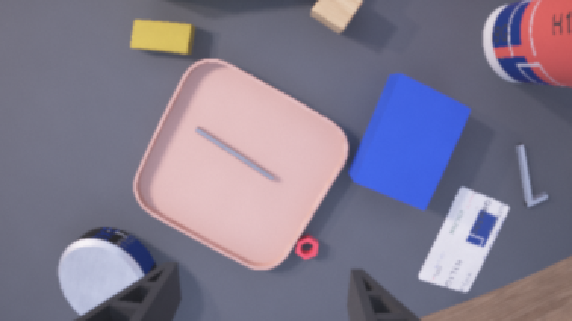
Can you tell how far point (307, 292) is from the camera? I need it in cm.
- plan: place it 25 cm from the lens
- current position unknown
31.7 centimetres
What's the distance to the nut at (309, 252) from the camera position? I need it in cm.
30.6 centimetres
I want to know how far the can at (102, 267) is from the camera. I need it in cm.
27.8 centimetres
